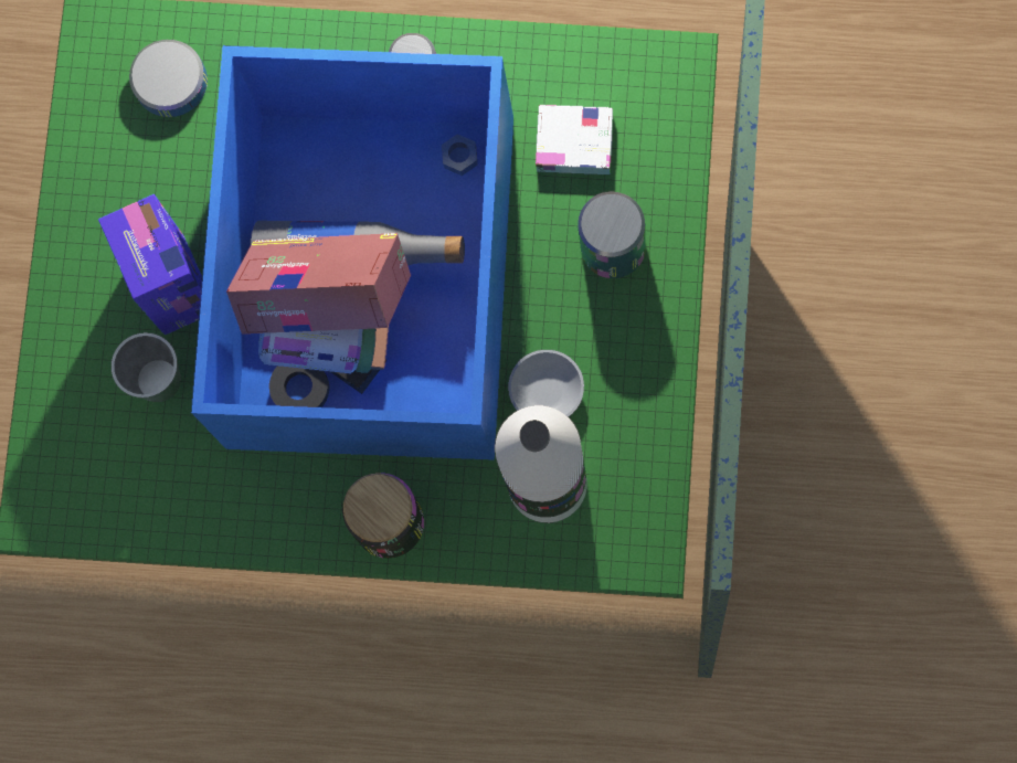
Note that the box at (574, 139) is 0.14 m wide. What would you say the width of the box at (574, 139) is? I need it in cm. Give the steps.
Real size ≈ 14.0 cm (given)
There's nothing to calculate: the width is 14.0 cm.
